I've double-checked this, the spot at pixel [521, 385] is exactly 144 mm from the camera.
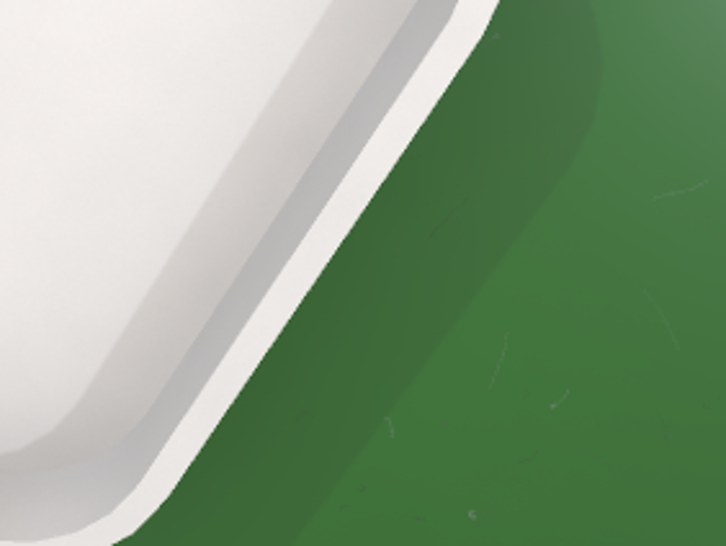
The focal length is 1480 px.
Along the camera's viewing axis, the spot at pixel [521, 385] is 144 mm out.
